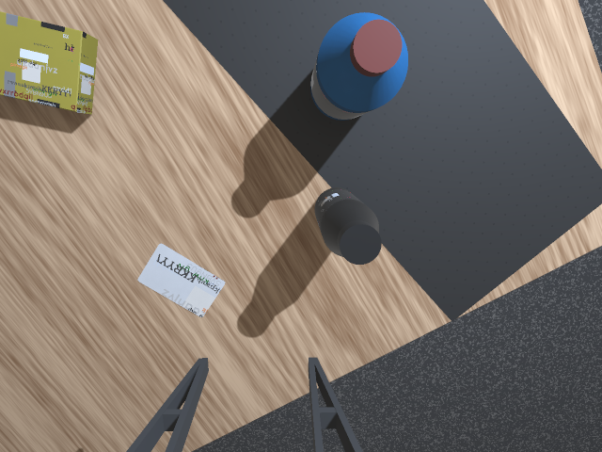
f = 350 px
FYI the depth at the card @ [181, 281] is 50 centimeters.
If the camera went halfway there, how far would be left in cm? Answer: 25 centimeters
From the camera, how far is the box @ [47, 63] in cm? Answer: 40 centimeters
